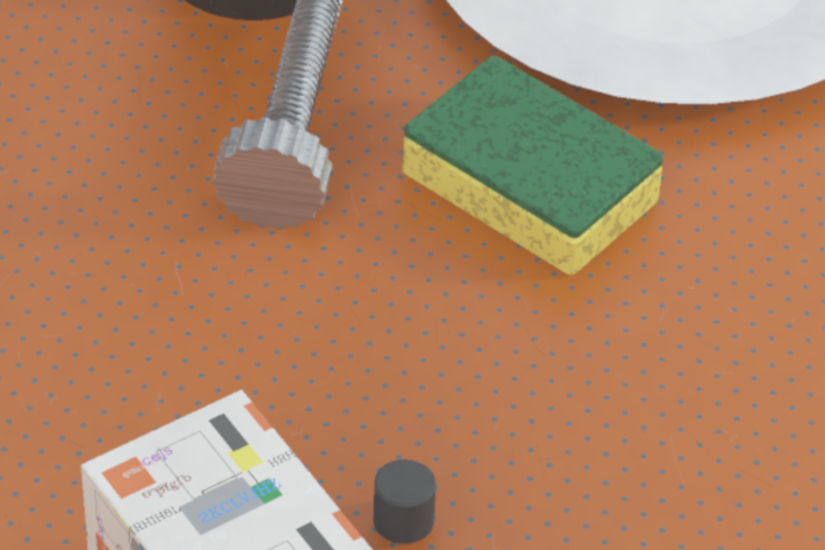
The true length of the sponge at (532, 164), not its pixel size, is 0.1m.
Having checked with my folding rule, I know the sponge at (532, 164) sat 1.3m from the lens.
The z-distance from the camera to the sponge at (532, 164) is 1.3m.
